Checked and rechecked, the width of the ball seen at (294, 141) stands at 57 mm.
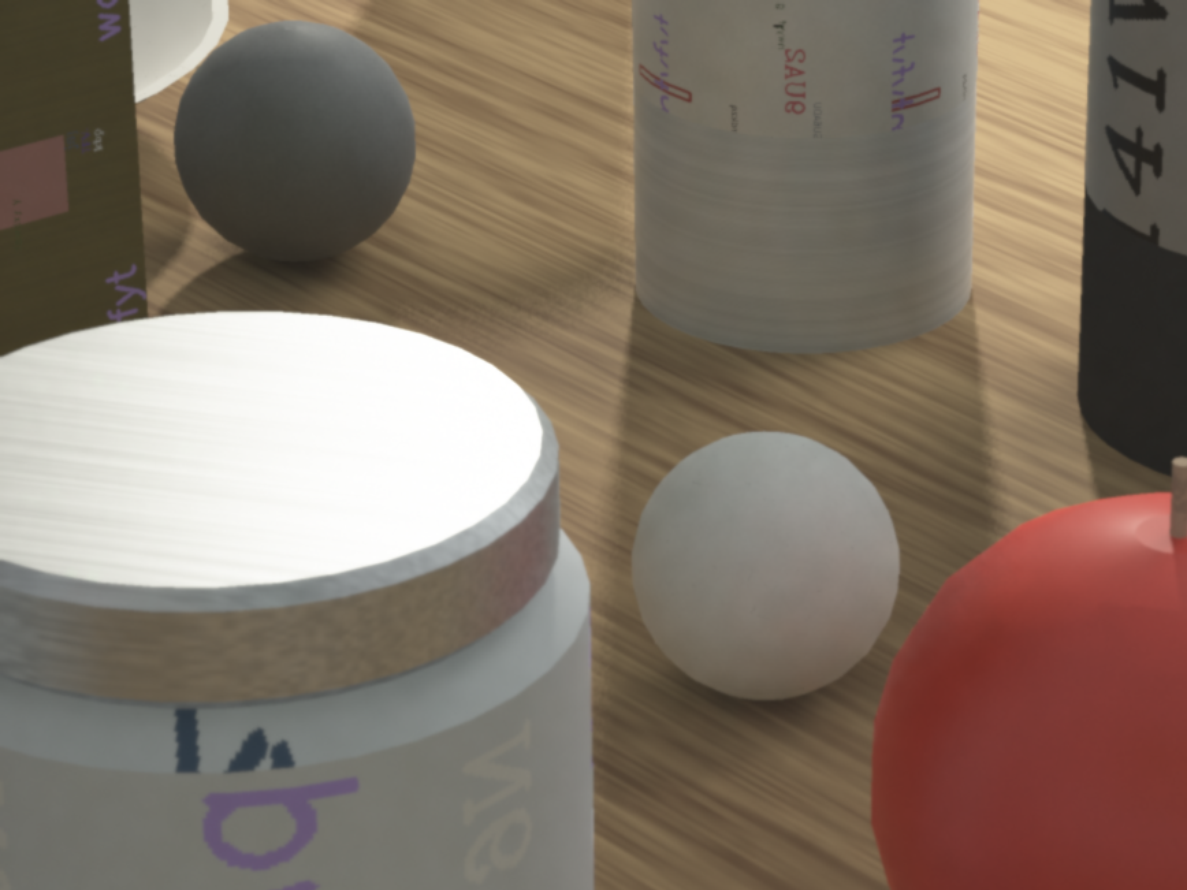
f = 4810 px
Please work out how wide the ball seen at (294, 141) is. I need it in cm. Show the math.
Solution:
Physical span = 5.7 cm (from the question)
No estimate is needed, so the answer is 5.7 cm.
